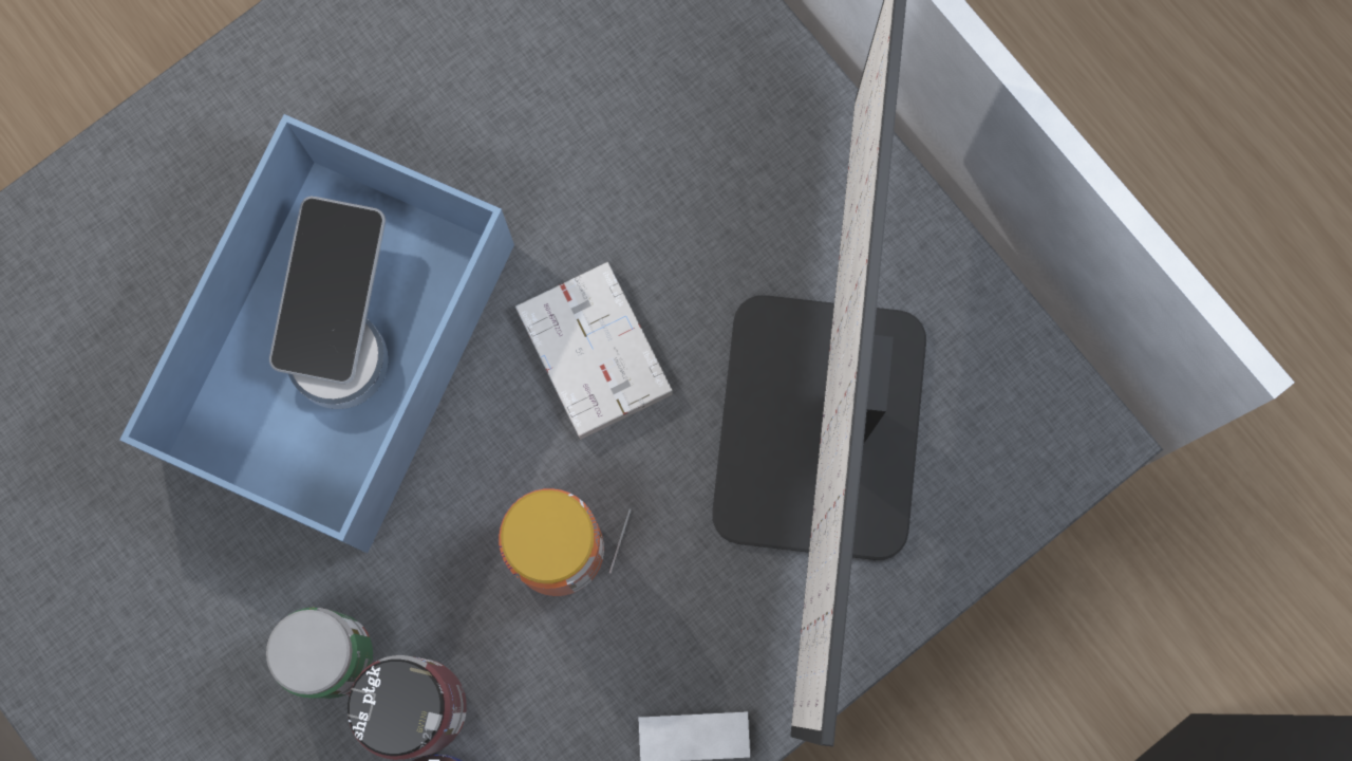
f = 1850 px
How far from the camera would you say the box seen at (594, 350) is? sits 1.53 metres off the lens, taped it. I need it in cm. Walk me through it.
Depth ≈ 153.0 cm, as given
There's nothing to calculate: the depth is 153.0 cm.
